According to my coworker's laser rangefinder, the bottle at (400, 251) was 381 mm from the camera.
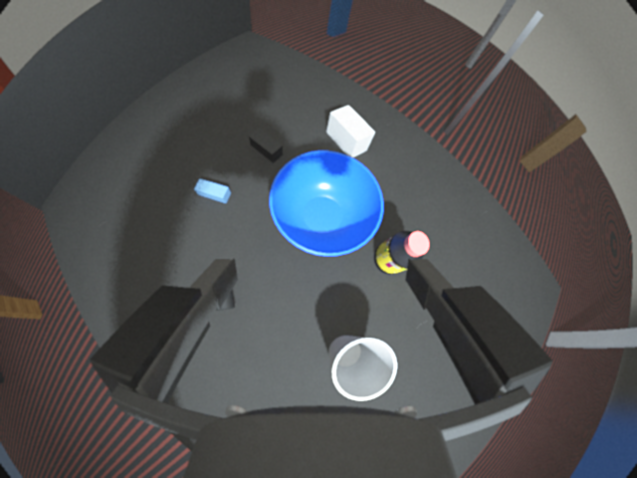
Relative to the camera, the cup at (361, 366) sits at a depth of 393 mm.
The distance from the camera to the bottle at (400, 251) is 381 mm.
